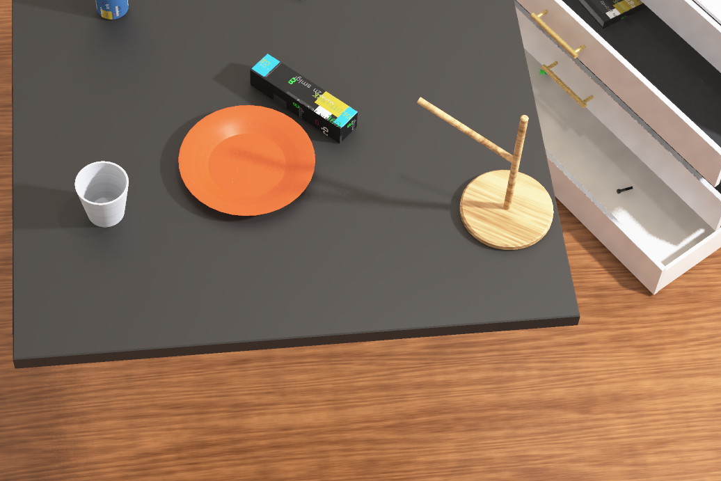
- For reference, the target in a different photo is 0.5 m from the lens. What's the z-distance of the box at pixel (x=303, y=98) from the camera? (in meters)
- The box at pixel (x=303, y=98) sits about 2.7 m away.
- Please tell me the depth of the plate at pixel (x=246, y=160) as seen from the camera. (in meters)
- It's 2.7 m away.
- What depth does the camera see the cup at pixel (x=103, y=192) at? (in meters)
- 2.7 m.
